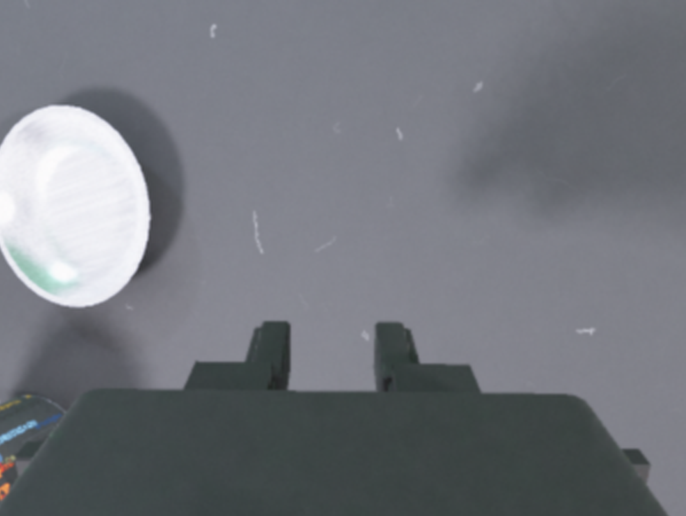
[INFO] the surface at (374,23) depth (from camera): 24.6 cm
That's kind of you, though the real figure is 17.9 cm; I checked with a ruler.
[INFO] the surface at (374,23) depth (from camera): 17.9 cm
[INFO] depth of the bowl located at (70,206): 22.2 cm
